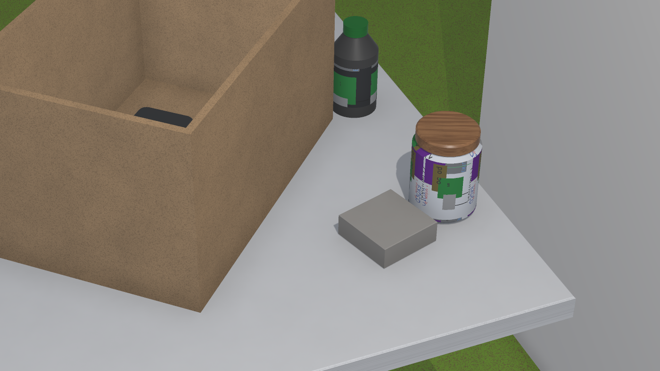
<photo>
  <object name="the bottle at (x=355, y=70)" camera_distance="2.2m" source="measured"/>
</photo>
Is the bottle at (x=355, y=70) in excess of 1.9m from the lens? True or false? True.
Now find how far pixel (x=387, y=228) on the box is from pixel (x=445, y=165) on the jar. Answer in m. Around 0.12m.
